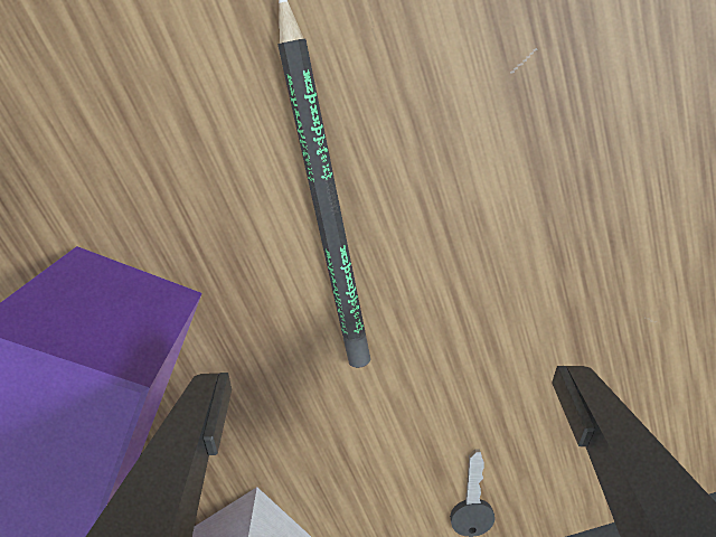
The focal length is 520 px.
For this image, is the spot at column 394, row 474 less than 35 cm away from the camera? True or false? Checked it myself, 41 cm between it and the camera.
False.
